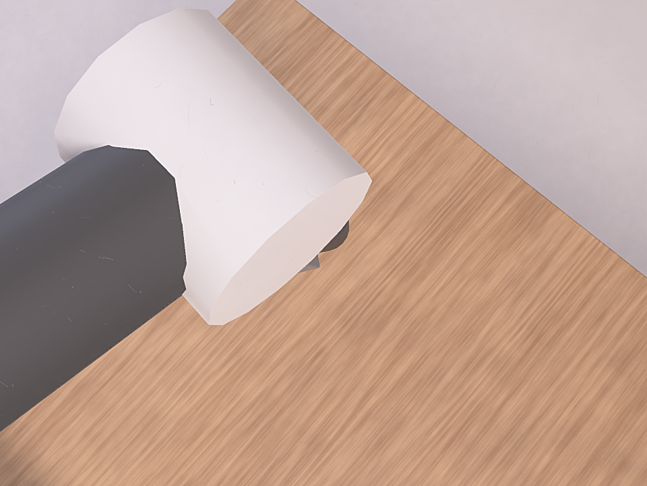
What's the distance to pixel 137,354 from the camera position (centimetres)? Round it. 88 cm
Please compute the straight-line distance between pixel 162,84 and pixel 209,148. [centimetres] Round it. 4 cm
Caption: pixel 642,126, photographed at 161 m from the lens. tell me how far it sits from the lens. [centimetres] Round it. About 161 cm, going by the photo. Is 161 m a typo?
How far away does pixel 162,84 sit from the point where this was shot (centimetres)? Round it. 37 cm
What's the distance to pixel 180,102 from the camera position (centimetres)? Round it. 36 cm
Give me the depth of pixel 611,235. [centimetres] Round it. 155 cm
